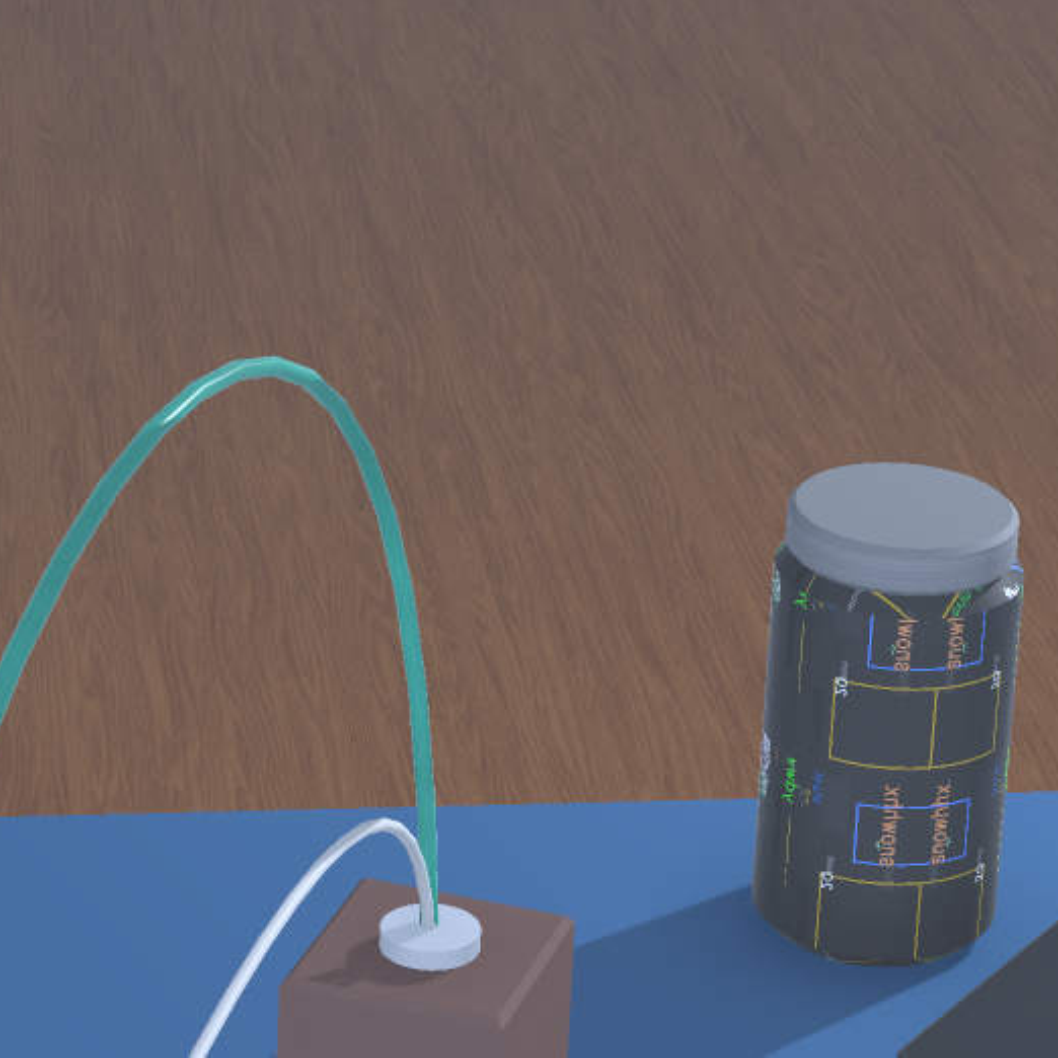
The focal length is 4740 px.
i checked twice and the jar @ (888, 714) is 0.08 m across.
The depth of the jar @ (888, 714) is 1.53 m.
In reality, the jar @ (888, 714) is 0.08 m wide.
